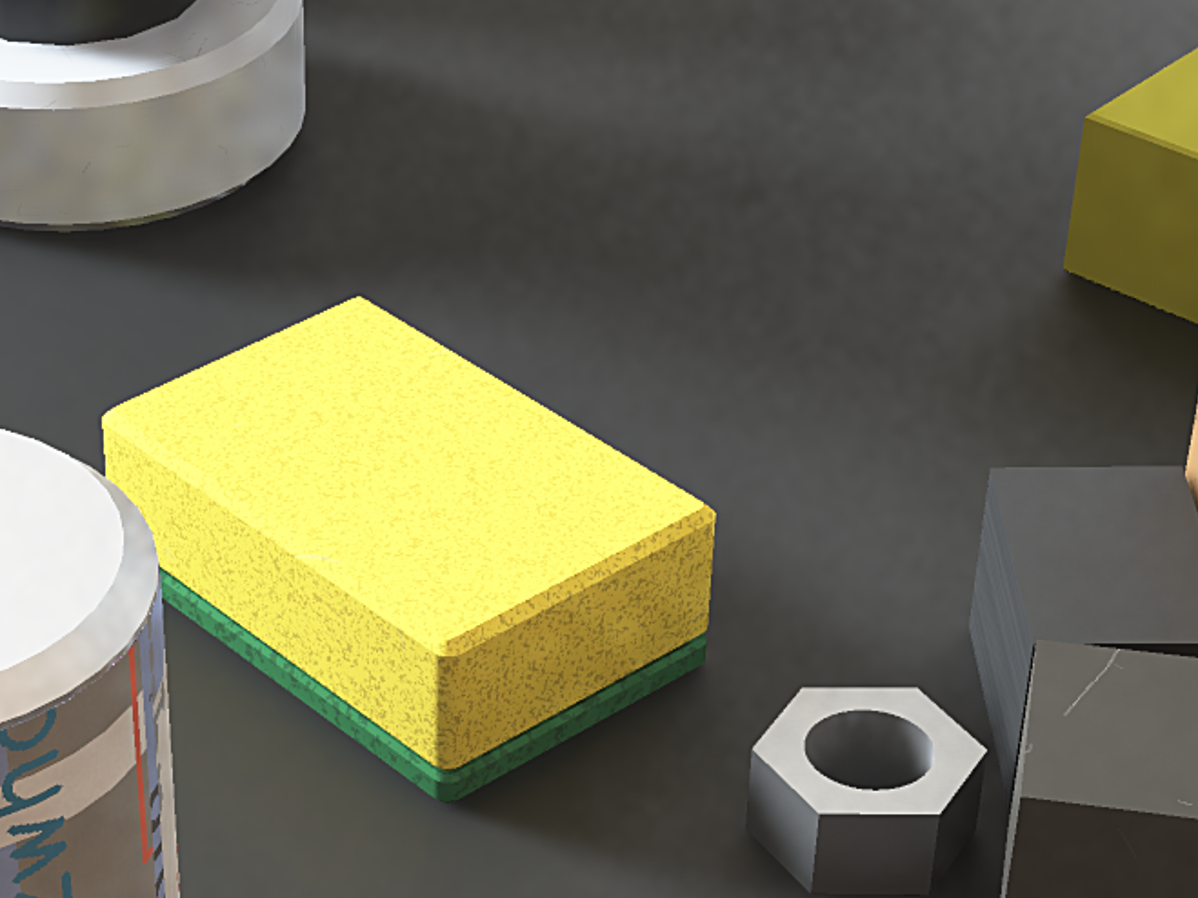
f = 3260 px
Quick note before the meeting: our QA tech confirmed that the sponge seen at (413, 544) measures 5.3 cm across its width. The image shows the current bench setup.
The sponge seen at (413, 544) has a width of 5.3 cm.
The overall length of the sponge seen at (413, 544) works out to 7.8 cm.
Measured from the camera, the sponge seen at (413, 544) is 42.4 cm away.
